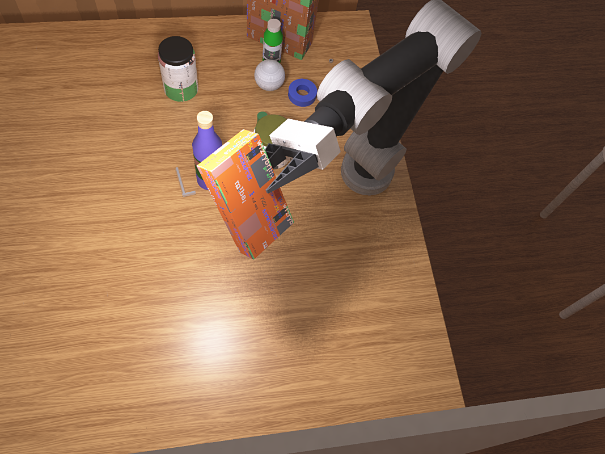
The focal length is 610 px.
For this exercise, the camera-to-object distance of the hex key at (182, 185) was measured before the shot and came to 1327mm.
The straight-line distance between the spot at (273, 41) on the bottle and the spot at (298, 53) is 102mm.
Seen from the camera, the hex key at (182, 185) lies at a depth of 1327mm.
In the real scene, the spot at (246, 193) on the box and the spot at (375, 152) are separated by 425mm, point to point.
